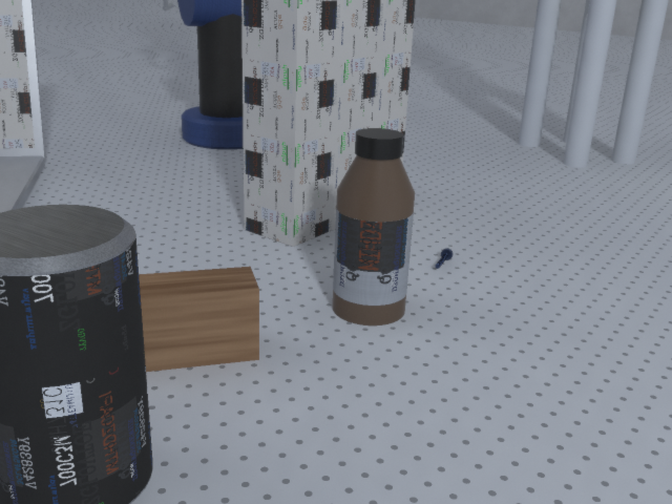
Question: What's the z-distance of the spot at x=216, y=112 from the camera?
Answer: 875 mm

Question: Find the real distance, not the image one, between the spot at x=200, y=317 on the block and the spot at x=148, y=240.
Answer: 208 mm

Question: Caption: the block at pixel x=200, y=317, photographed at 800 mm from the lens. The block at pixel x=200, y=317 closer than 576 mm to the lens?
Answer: No

